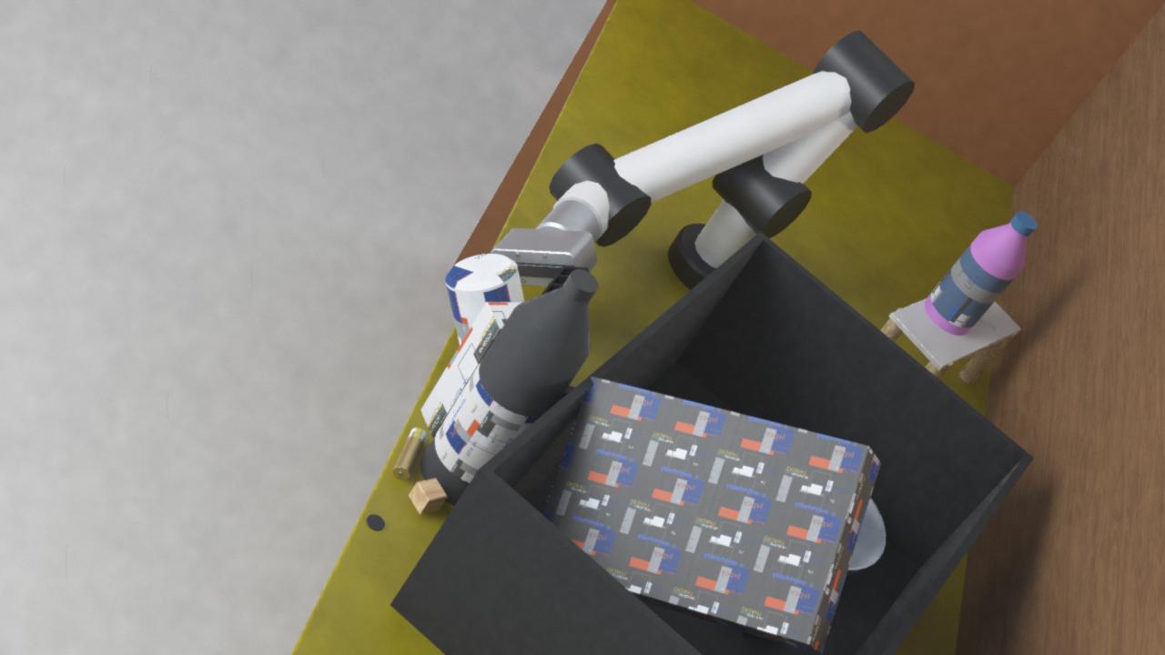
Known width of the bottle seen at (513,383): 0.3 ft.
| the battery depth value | 7.5 ft |
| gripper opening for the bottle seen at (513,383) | 0.3 ft |
